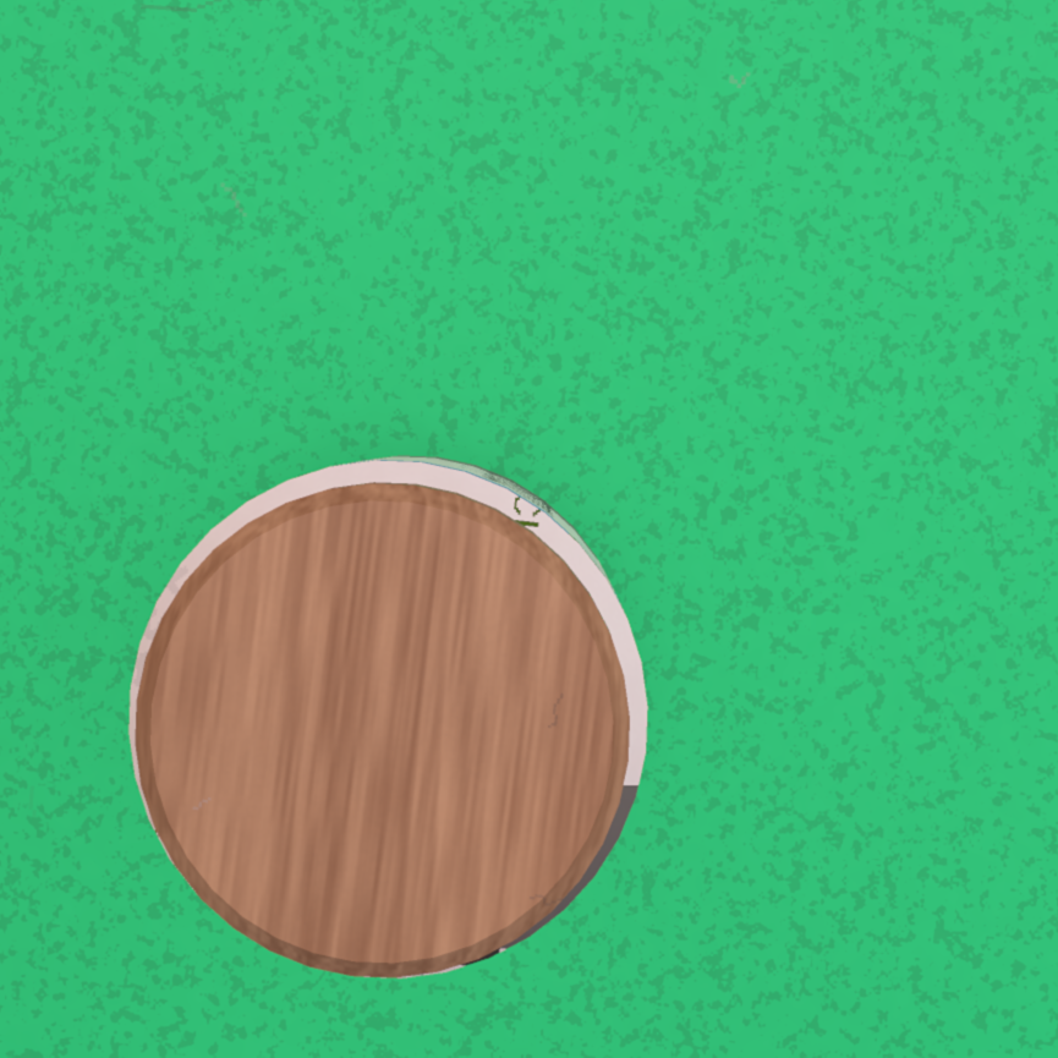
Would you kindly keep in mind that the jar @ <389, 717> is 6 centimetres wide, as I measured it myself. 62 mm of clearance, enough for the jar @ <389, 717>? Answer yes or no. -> Yes.
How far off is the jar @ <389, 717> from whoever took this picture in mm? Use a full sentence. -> The jar @ <389, 717> sits 447 mm from the camera.
